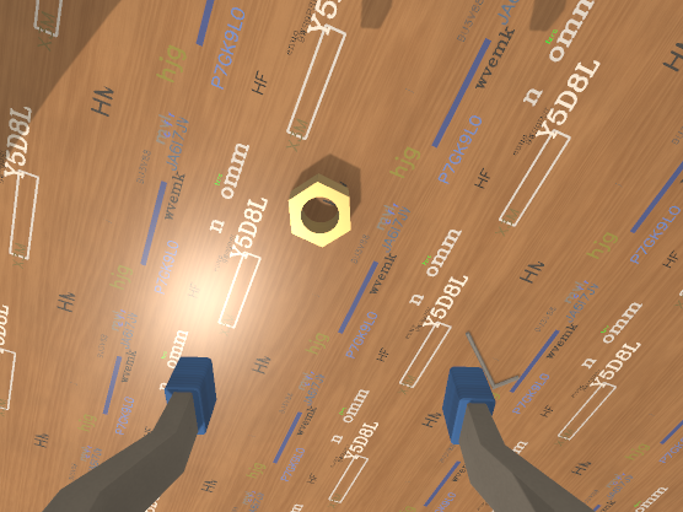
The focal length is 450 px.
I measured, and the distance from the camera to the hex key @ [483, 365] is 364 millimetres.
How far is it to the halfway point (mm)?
182 millimetres
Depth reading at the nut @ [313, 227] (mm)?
302 millimetres
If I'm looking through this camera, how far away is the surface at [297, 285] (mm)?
334 millimetres
